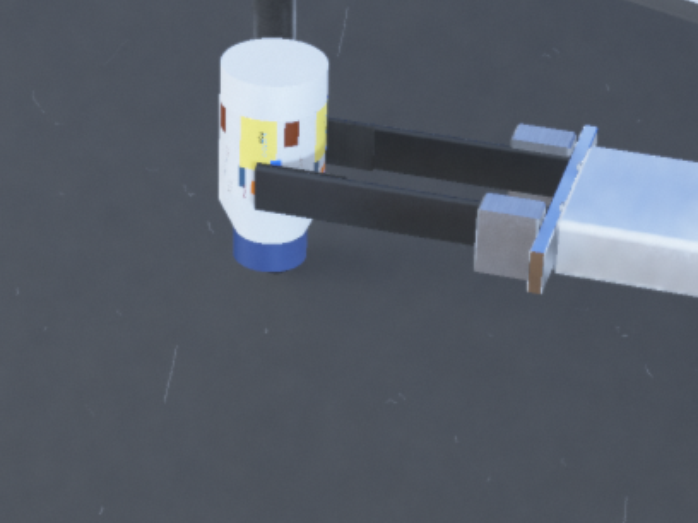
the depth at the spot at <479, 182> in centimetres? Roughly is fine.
115

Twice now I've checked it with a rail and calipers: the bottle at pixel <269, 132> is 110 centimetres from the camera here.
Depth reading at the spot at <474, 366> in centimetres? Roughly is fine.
205

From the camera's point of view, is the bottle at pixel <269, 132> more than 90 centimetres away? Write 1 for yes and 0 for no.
1

